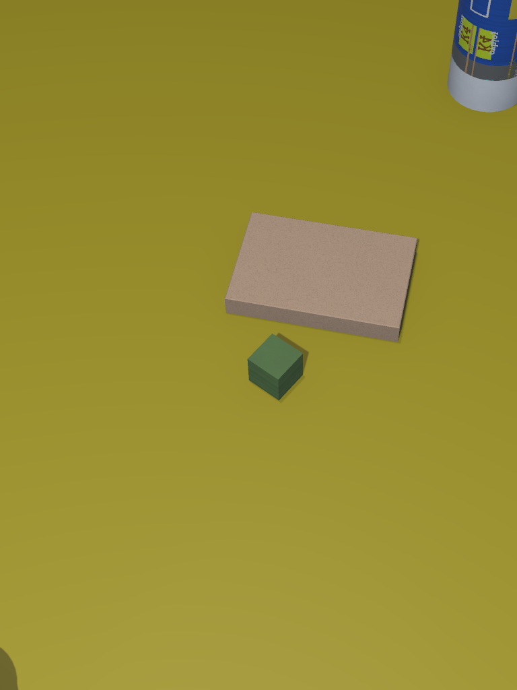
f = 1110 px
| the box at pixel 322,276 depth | 940 mm |
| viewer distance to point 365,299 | 925 mm |
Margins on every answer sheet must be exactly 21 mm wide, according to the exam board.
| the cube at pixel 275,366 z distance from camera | 878 mm |
